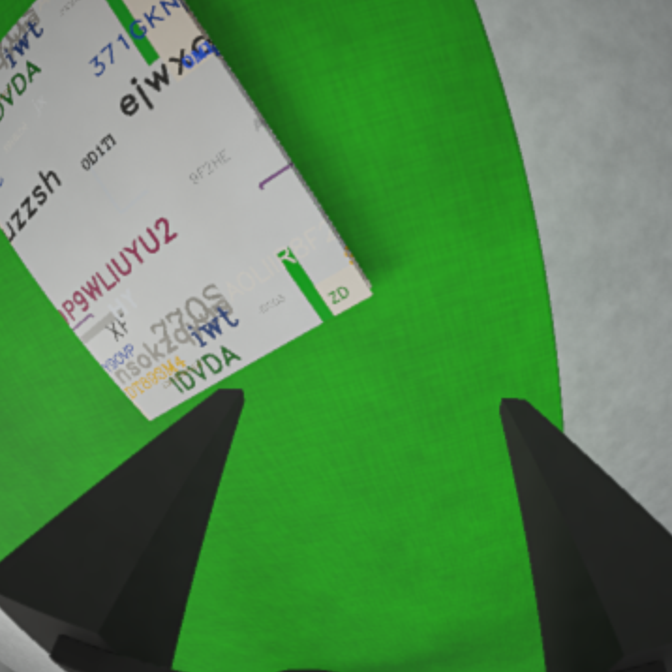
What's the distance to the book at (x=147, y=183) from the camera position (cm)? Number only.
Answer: 15.3
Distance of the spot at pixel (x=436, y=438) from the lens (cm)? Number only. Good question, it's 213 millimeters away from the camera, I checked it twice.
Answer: 21.3
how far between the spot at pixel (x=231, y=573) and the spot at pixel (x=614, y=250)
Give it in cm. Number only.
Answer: 90
